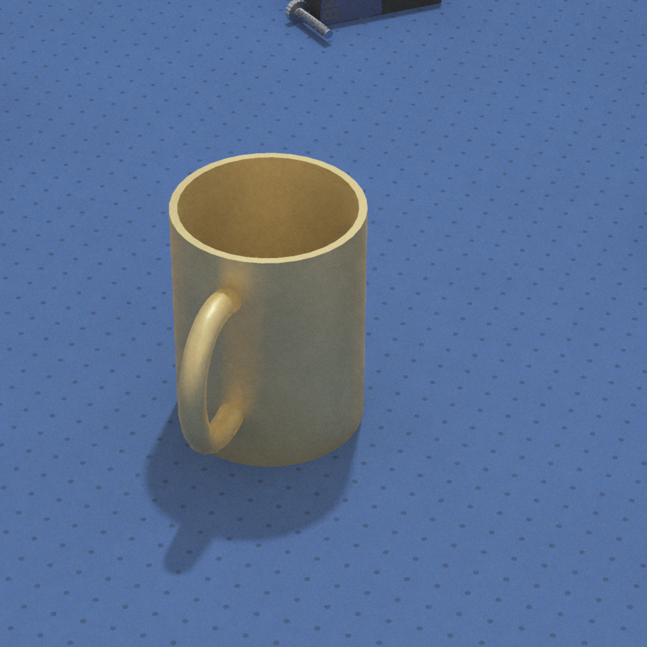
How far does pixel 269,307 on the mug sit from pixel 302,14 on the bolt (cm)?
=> about 34.3 cm
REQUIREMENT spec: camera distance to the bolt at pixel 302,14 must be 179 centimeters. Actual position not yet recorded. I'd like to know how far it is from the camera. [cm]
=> about 110.7 cm
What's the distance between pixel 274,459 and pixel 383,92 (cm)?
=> about 27.8 cm
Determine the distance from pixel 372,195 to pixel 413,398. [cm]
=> about 14.5 cm
